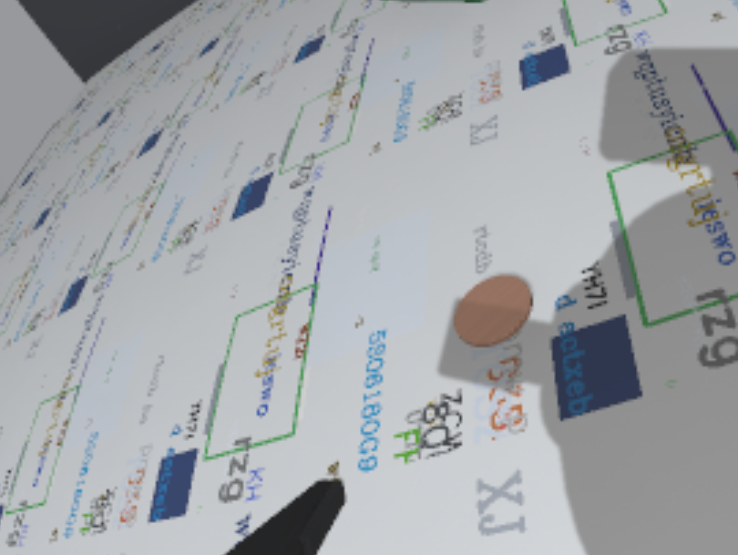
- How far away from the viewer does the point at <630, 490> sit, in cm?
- 13.5 cm.
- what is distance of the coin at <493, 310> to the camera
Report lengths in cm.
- 19 cm.
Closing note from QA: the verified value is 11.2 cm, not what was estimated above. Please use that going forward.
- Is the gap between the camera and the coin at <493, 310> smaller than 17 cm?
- Yes.
